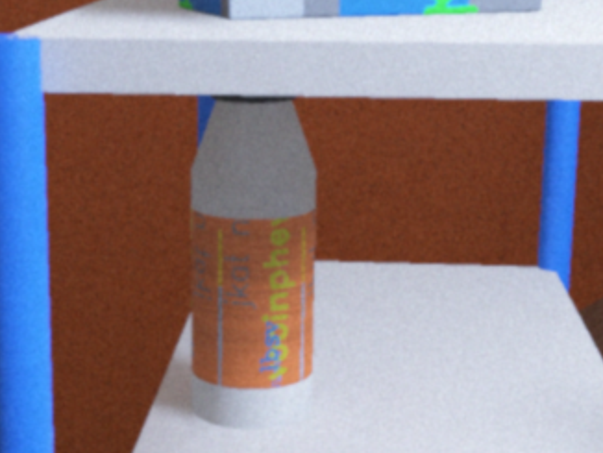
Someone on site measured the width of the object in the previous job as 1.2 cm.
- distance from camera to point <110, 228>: 305.2 cm
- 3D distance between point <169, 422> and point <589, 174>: 244.7 cm
